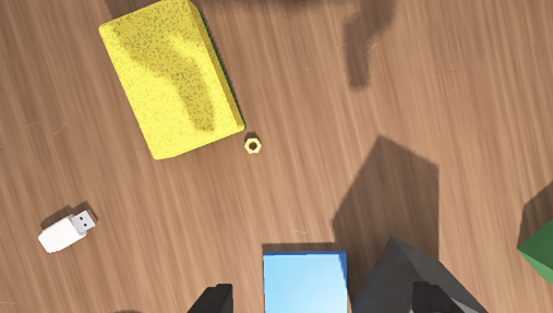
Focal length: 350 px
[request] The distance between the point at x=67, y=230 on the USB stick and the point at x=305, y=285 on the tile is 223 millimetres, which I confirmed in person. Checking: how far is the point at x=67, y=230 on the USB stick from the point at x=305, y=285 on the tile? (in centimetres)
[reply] 22.3 cm
